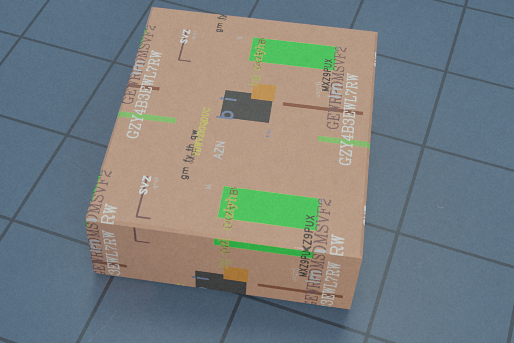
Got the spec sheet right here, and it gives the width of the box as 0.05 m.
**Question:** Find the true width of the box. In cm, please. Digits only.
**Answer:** 5

